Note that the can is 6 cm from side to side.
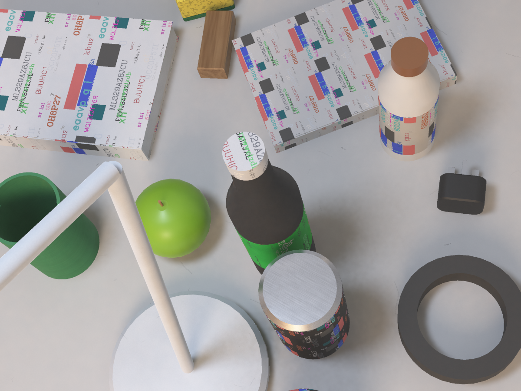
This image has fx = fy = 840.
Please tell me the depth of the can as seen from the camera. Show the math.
Real span ≈ 6.0 cm (your figure)
Edges: (265, 314), (344, 295)
Span in the image = sqrt((344 - 265)^2 + (314 - 295)^2) = 81 px
Distance = focal length * real span / span in the image = 840 * 6.0 / 81 = 62.2 cm
